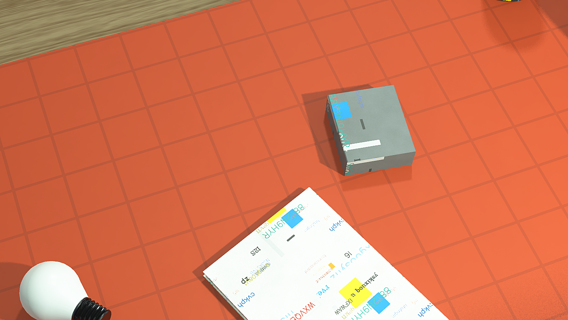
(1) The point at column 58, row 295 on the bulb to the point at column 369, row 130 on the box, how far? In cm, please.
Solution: 34.8
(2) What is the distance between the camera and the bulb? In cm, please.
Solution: 85
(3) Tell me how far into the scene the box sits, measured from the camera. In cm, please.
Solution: 97.8
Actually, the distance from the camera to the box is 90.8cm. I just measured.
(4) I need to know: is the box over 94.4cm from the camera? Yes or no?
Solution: no
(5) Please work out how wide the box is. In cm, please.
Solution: 7
